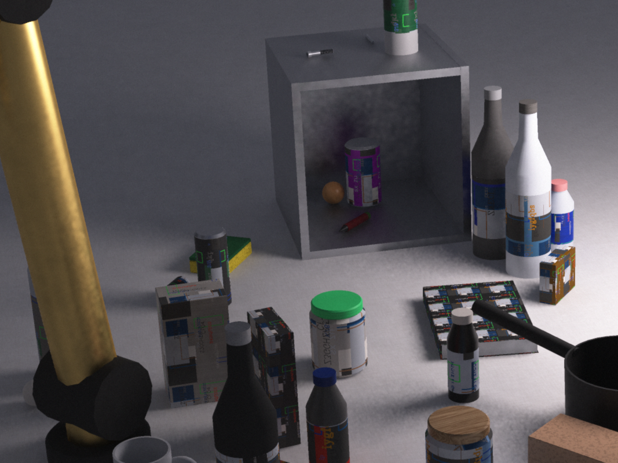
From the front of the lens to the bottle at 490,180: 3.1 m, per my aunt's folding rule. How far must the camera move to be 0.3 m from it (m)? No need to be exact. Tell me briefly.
That comes to 2.8 m.

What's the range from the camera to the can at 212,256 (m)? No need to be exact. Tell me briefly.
3 m.

